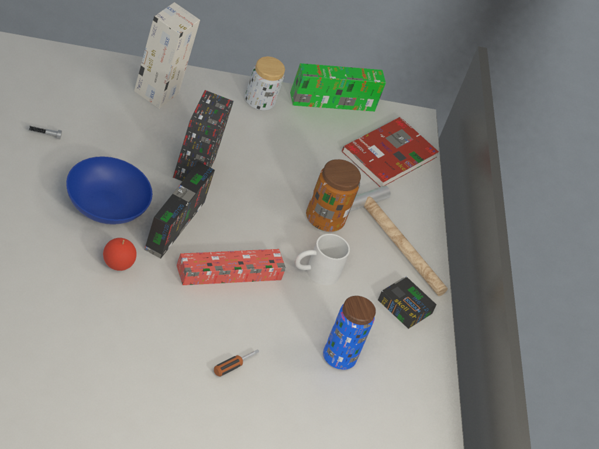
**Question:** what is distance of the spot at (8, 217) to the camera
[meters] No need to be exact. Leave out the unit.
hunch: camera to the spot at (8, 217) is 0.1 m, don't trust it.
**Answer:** 3.9

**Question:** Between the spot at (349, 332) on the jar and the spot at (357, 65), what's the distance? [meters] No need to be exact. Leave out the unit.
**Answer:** 2.2

